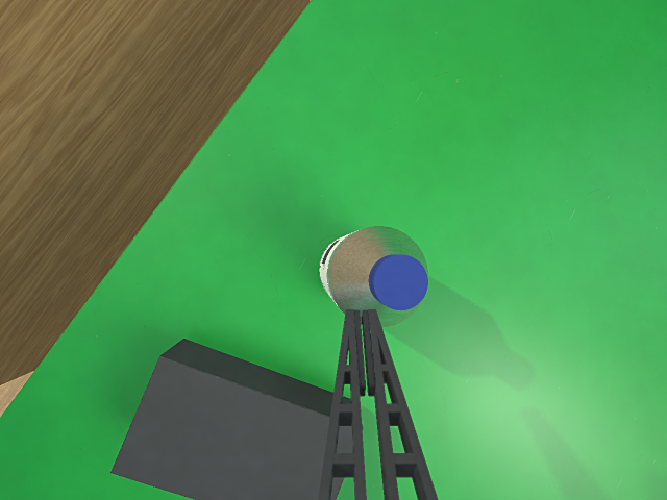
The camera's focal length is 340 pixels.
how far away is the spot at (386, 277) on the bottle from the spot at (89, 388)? 0.306m.
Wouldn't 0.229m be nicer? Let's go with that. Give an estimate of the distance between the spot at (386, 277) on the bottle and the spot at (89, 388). 0.306m.
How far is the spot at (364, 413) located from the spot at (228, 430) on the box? 0.135m.
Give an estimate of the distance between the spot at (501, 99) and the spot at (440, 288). 0.211m.
